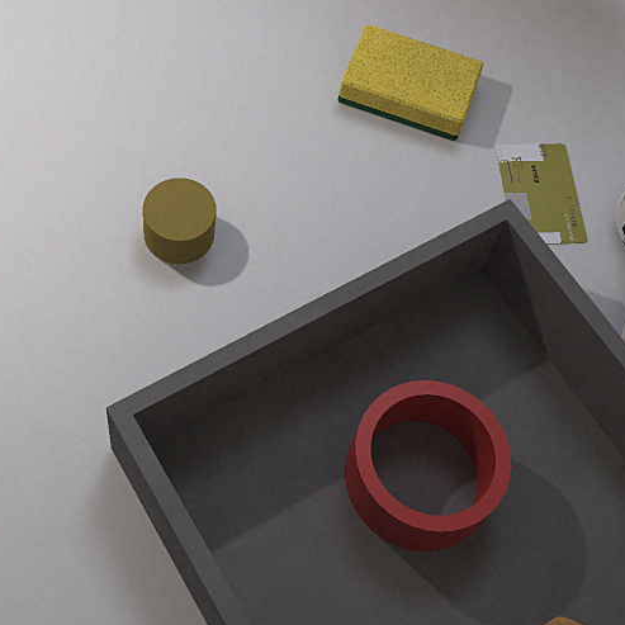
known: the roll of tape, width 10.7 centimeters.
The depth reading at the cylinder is 91.9 centimeters.
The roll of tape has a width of 10.7 centimeters.
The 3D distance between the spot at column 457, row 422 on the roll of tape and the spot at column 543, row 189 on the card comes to 24.6 centimeters.
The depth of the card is 99.1 centimeters.
